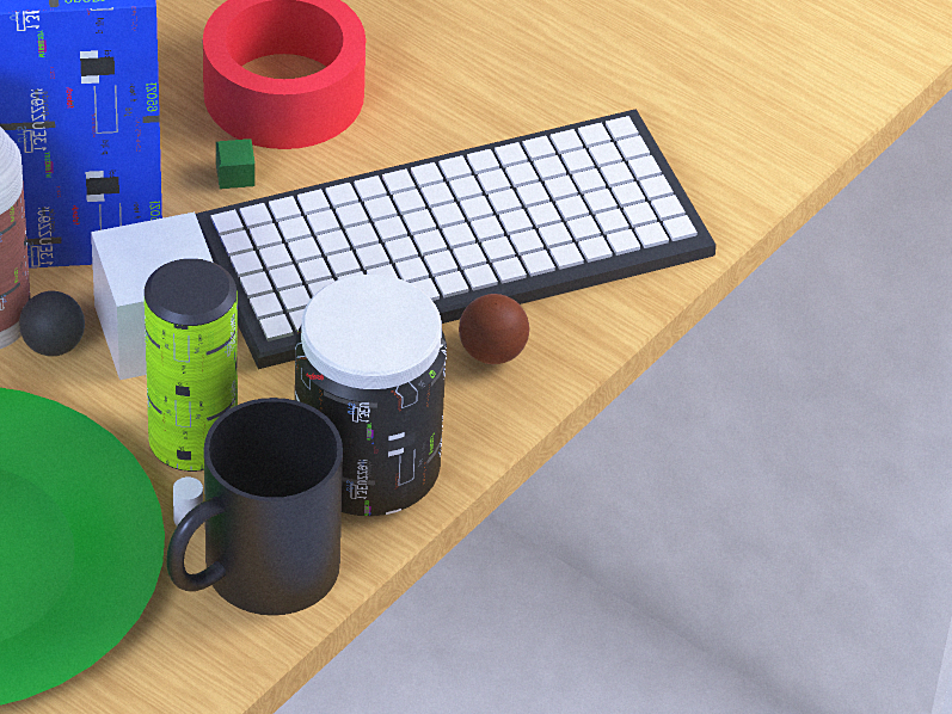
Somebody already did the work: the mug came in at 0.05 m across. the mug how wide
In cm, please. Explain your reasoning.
Real span = 5.0 cm, as given
No estimate is needed, so the answer is 5.0 cm.
